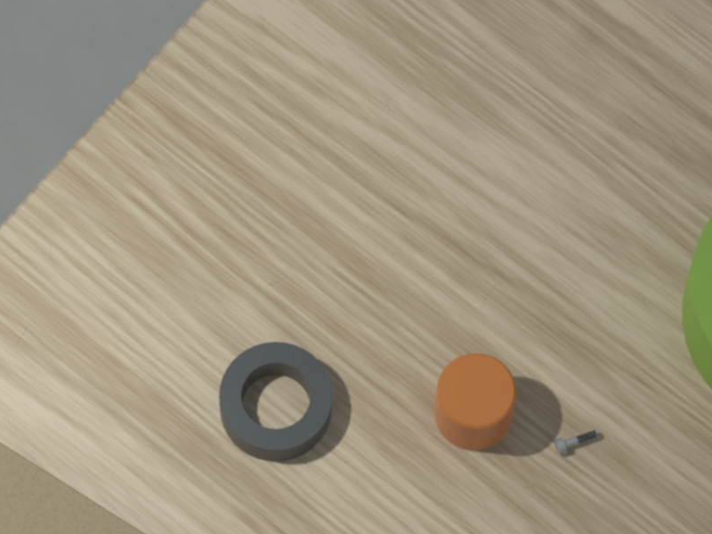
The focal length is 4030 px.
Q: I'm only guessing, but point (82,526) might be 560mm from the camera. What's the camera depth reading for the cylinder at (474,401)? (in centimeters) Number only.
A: 184
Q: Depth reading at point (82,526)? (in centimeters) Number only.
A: 183
